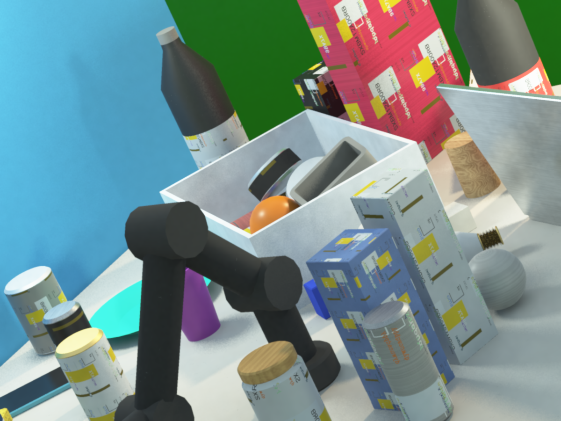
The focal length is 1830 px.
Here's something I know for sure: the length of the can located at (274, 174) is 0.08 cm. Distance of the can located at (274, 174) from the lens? 2.61 meters
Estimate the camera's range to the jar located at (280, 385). 1.91 meters
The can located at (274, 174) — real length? Roughly 0.08 meters. The 0.08 cm figure must have the wrong number or unit.
